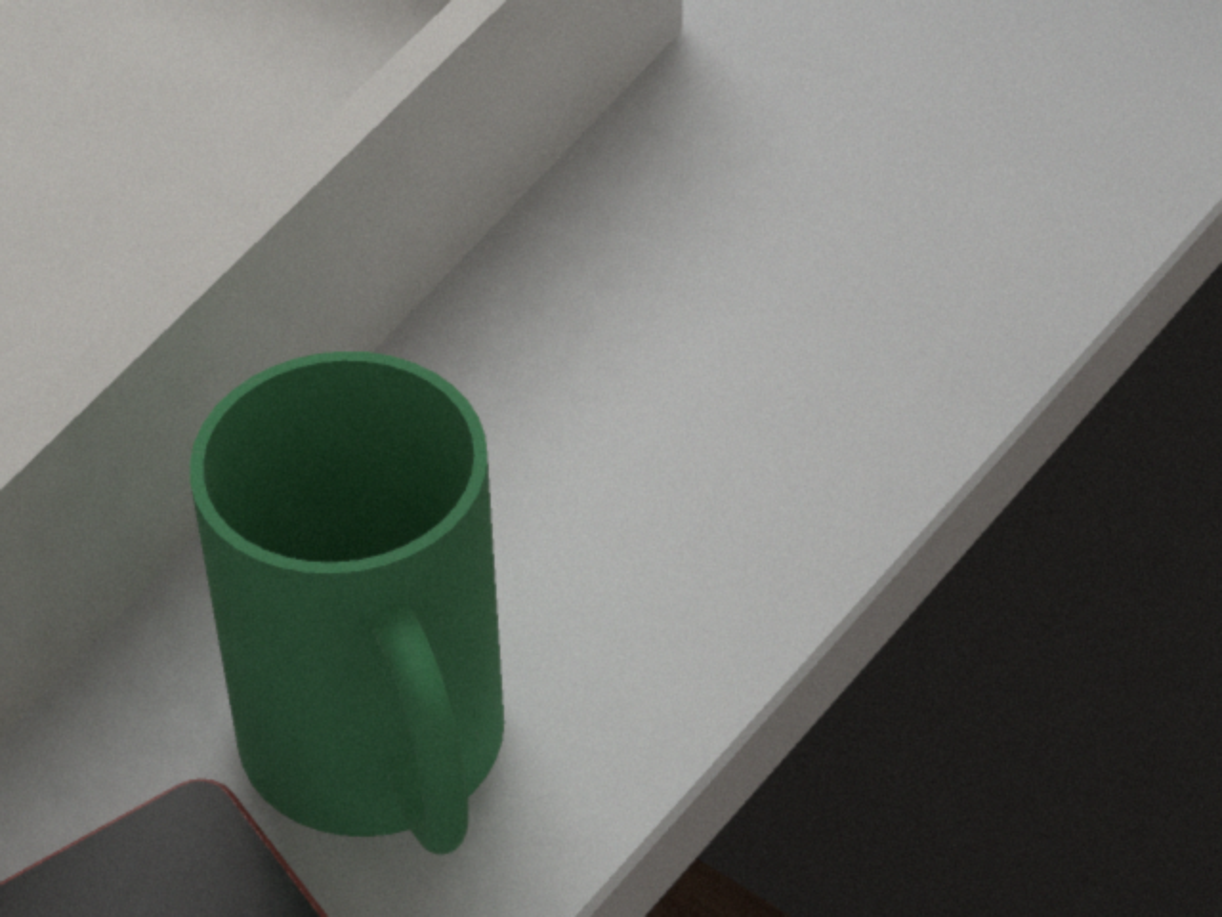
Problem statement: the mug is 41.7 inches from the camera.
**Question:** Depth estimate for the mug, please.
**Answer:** 41.7 inches

